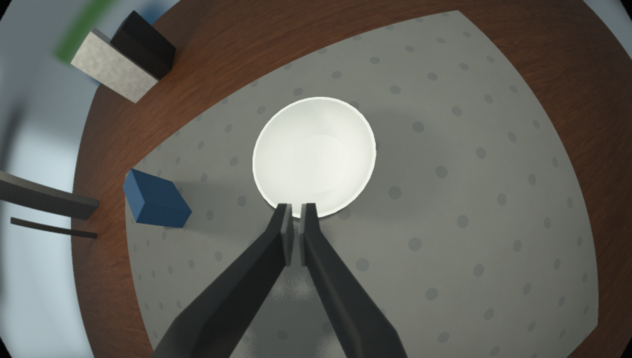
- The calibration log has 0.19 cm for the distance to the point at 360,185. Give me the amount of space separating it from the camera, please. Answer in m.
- About 0.192 meters, going by the photo. Is 0.19 cm a typo?
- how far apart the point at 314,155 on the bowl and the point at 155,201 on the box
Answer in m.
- About 0.208 meters.
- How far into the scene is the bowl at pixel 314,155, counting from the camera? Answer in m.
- About 0.243 meters.
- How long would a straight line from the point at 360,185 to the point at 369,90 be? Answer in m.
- About 0.13 meters.
